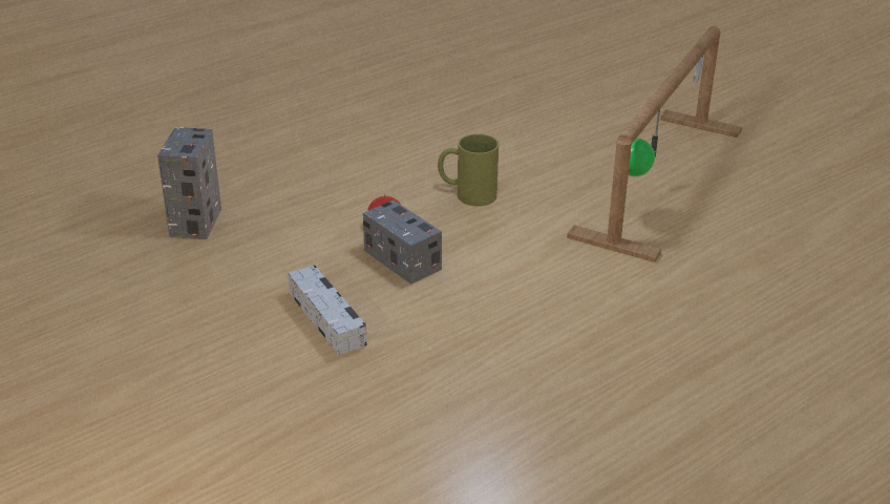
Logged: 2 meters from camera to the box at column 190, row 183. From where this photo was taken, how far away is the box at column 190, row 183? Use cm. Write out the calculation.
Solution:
Depth ≈ 200.0 cm, as given
There's nothing to calculate: the depth is 200.0 cm.
